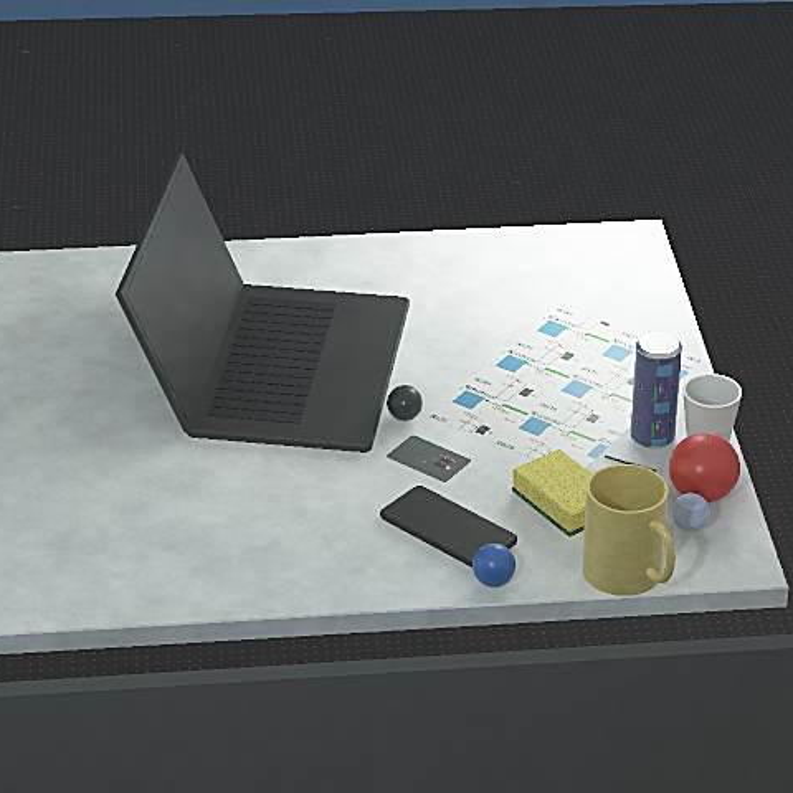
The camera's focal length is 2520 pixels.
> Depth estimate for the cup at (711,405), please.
9.7 feet
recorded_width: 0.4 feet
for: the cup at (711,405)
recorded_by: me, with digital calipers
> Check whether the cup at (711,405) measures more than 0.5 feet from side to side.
no
